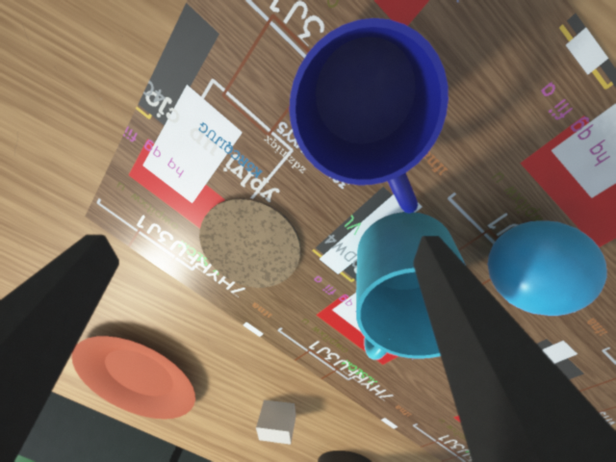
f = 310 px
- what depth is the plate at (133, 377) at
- 432 mm.
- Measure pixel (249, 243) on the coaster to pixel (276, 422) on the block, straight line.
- 257 mm.
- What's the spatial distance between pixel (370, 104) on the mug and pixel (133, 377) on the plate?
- 469 mm.
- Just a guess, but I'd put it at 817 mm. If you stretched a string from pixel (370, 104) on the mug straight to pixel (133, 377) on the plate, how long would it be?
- 469 mm.
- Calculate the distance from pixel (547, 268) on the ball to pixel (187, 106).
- 273 mm.
